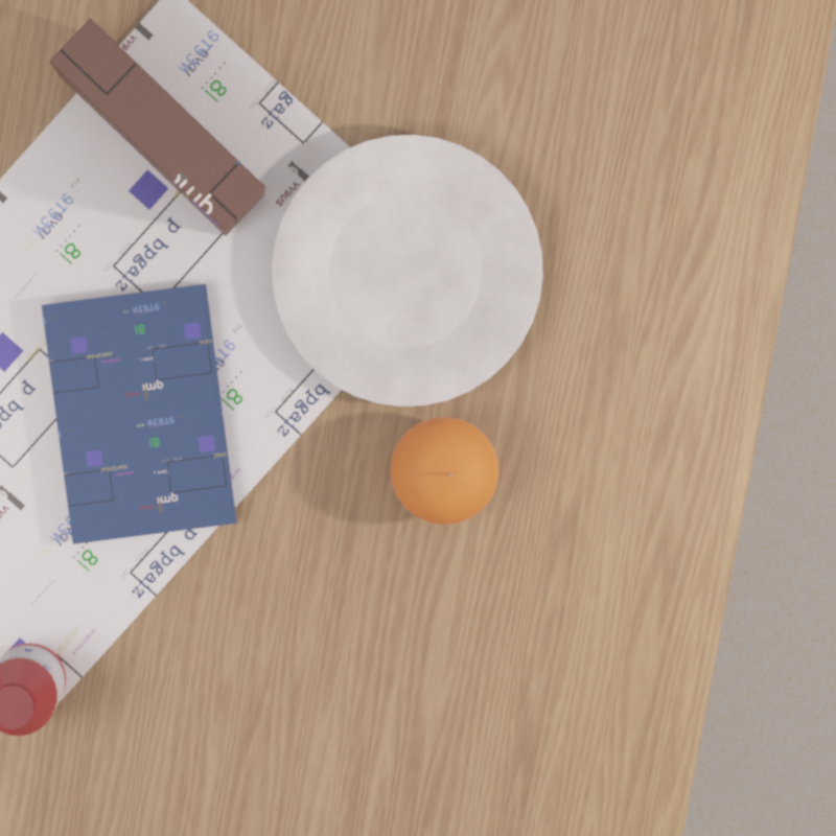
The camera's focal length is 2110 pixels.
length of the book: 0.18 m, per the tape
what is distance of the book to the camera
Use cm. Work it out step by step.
Physical span ≈ 18.0 cm, as given
Opposite edges: (123, 295), (154, 533)
Span in the image = √((154 - 123)² + (533 - 295)²) = 240 px
Distance from the camera = focal length × physical span / span in the image = 2110 × 18.0 / 240 = 158.2 cm
